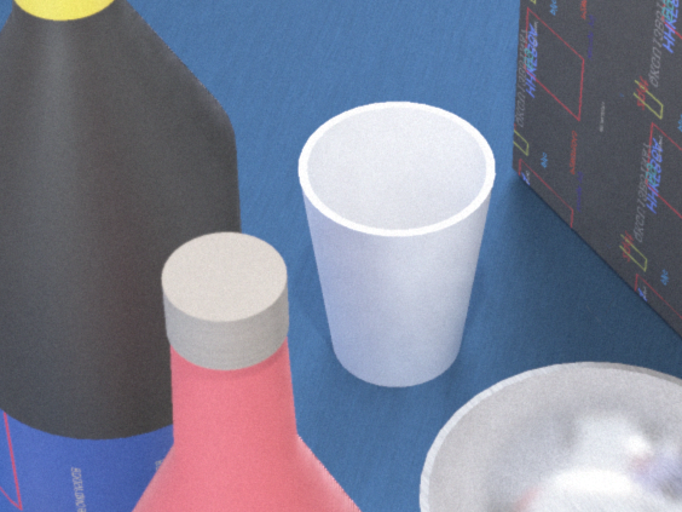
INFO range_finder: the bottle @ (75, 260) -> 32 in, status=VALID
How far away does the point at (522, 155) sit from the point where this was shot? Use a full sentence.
The z-distance from the camera to the point at (522, 155) is 48 in.
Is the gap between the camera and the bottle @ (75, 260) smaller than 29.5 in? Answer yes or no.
No.
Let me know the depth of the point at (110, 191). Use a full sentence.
The depth at the point at (110, 191) is 31.8 in.
